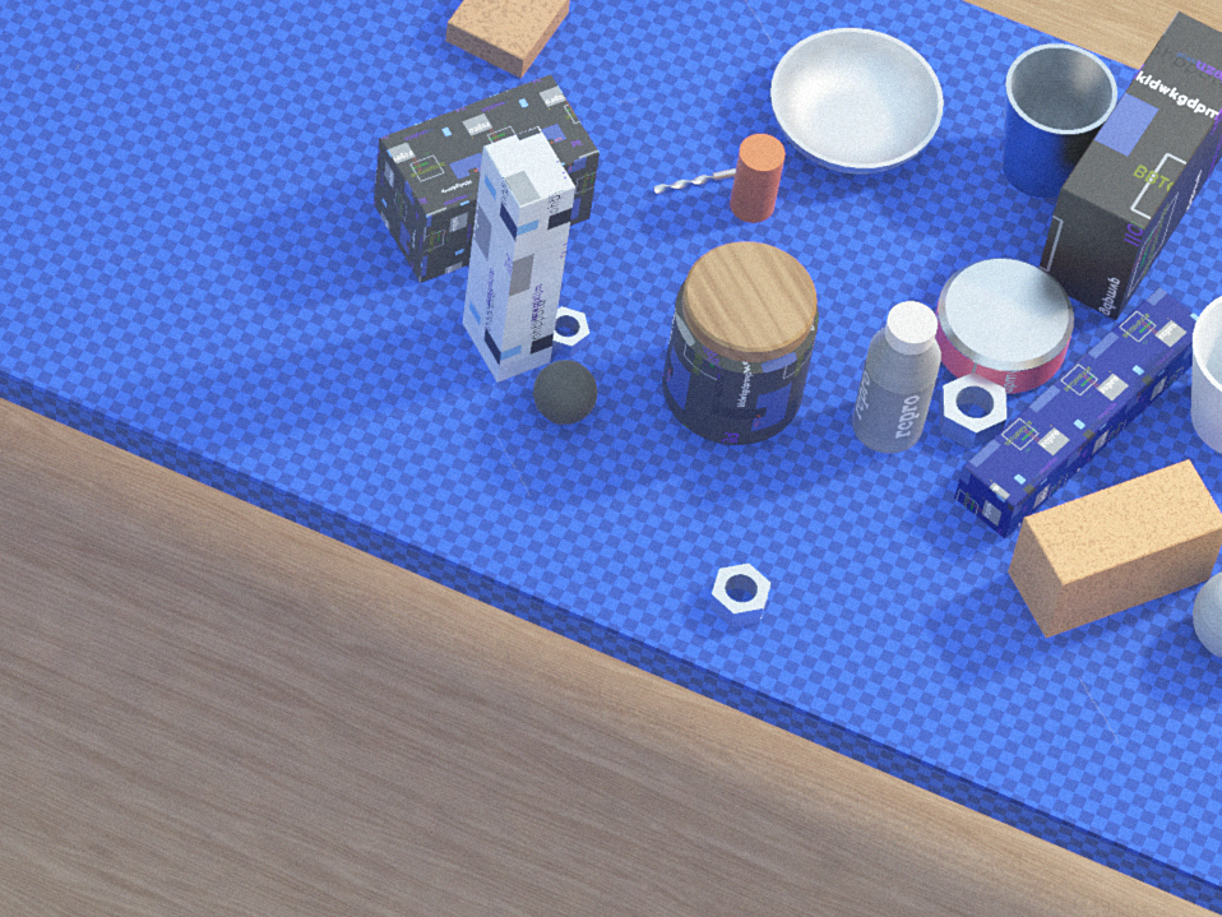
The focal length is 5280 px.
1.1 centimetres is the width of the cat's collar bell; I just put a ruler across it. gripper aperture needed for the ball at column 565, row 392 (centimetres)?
Close to 4 centimetres.
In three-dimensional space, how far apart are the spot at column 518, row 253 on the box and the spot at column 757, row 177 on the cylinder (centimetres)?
22 centimetres
